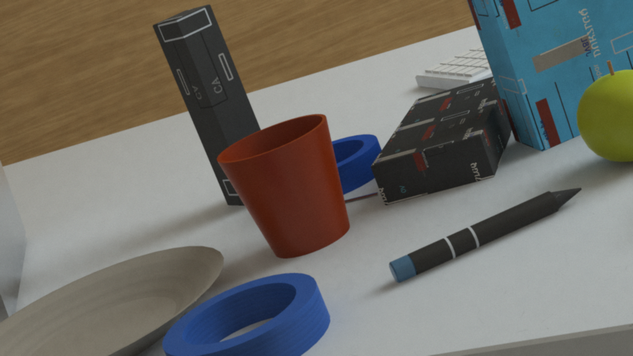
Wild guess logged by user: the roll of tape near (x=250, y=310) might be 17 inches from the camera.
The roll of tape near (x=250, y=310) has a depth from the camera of 29 inches.
